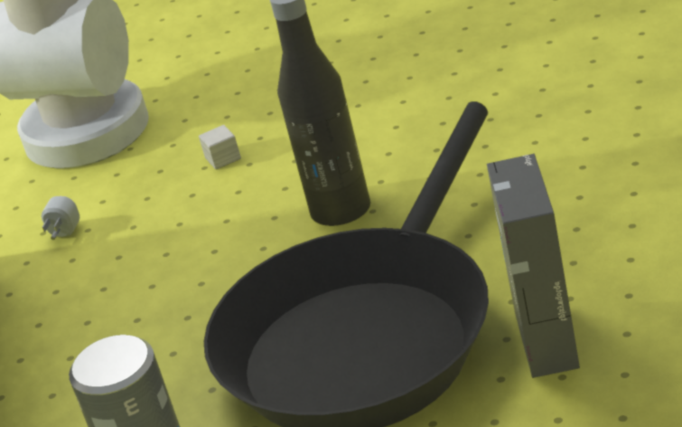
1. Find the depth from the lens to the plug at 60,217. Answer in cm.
155 centimeters
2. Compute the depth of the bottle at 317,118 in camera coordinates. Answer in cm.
141.8 centimeters
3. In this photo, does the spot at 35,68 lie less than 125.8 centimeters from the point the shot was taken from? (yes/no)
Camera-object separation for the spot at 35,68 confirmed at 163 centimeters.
No
